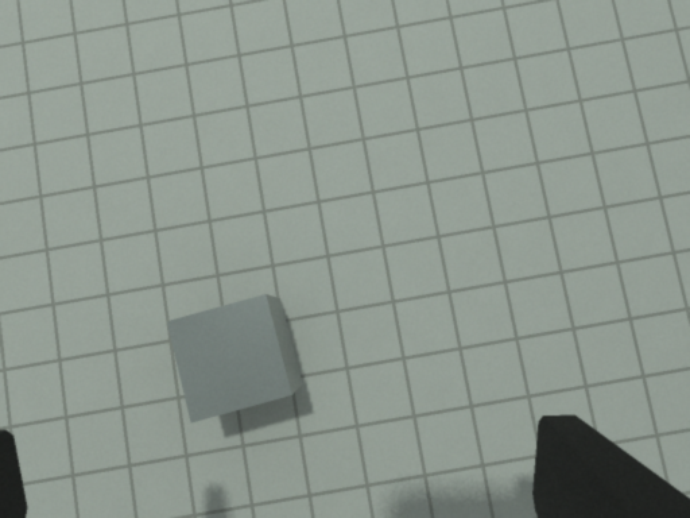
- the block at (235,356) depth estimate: 0.167 m
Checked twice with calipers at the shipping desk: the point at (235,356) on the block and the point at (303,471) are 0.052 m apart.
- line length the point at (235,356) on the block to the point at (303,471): 0.052 m
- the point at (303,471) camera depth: 0.191 m
